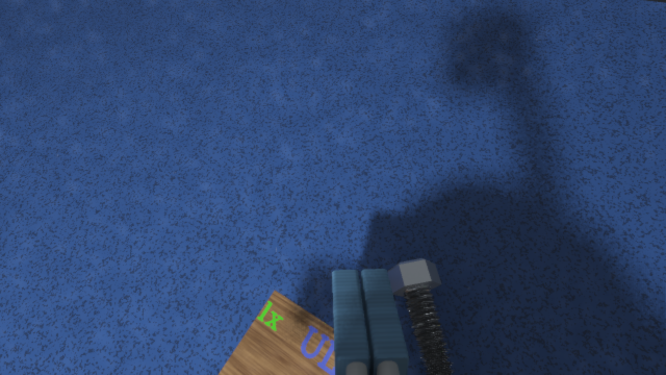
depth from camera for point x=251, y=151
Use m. Somewhere near 0.202 metres.
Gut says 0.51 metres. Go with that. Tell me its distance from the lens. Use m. Somewhere near 0.202 metres.
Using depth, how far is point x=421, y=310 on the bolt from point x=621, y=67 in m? Roughly 0.192 metres.
